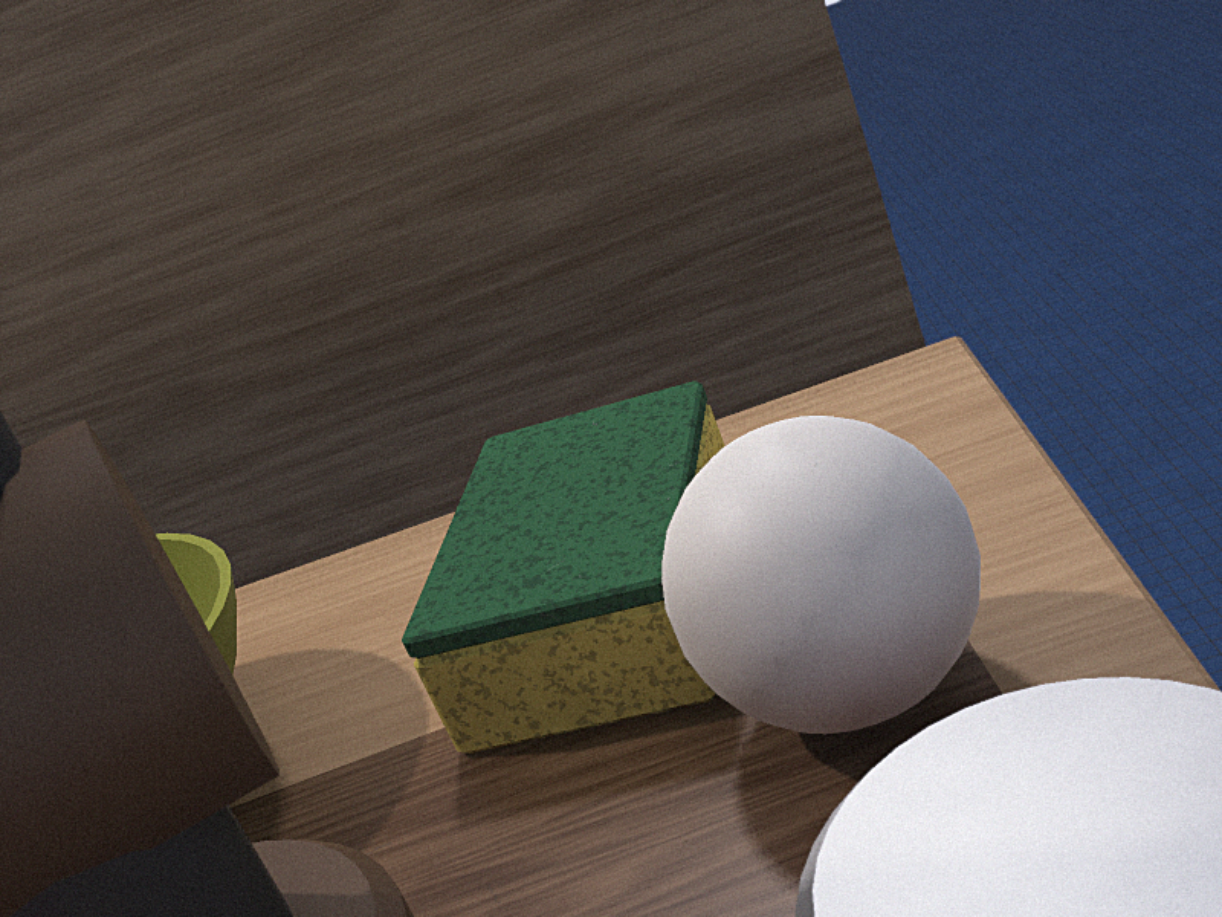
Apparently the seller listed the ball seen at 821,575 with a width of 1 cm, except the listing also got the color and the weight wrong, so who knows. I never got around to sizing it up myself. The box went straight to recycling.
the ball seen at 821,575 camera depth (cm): 28
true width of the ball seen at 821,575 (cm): 6
